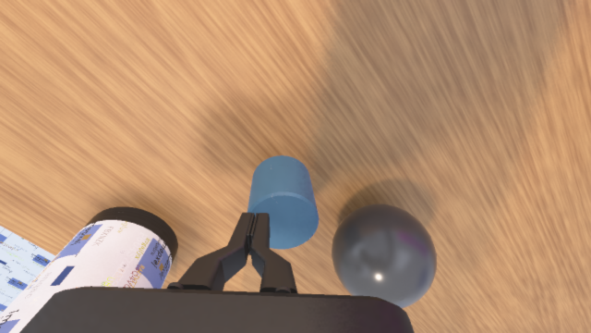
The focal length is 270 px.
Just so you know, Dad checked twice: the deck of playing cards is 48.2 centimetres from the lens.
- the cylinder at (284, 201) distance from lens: 14 centimetres.
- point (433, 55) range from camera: 15.5 centimetres.
